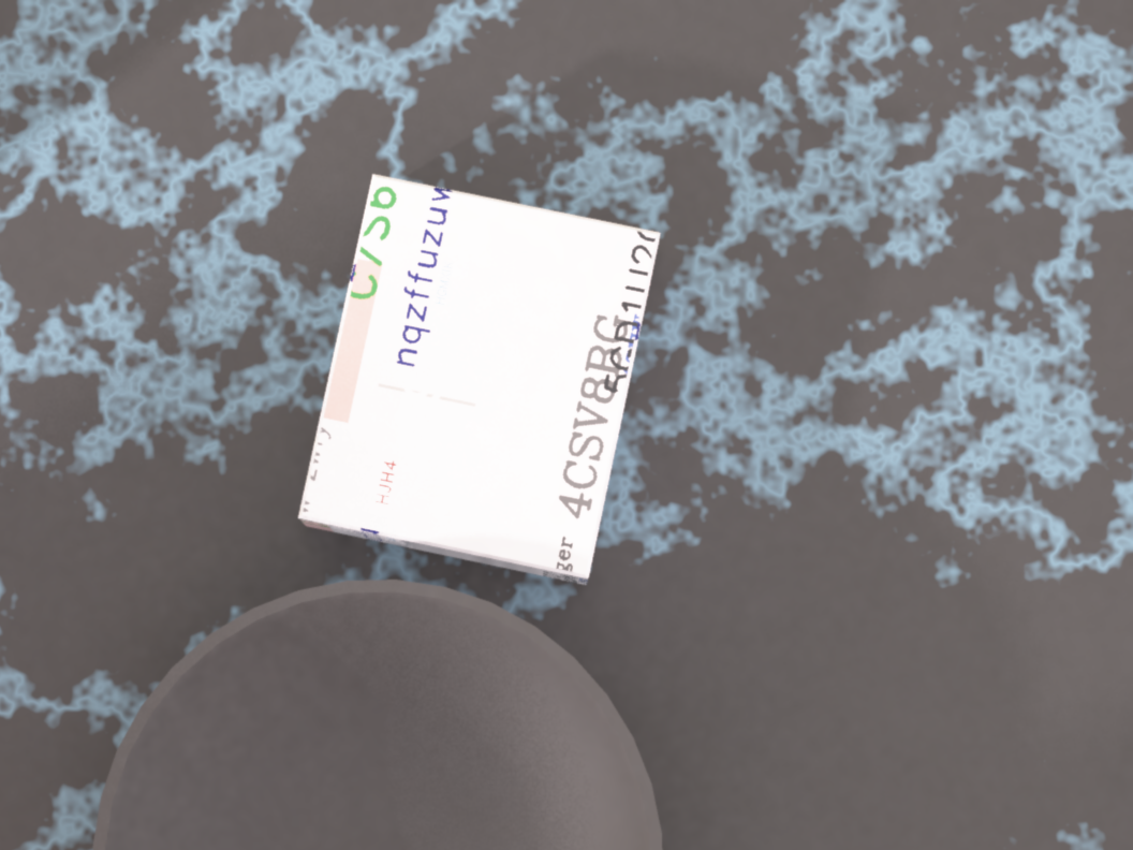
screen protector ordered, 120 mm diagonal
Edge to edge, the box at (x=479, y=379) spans 72 mm.
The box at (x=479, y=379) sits 801 mm from the camera.
